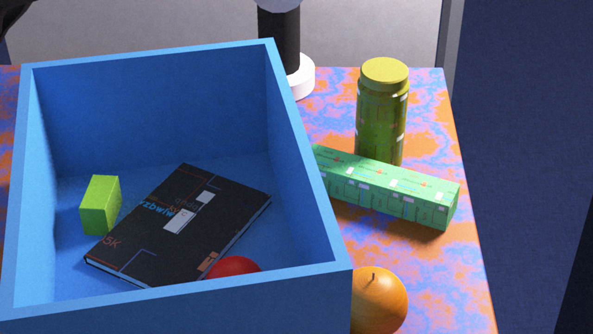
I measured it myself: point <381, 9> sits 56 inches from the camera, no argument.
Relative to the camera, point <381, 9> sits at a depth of 56 inches.
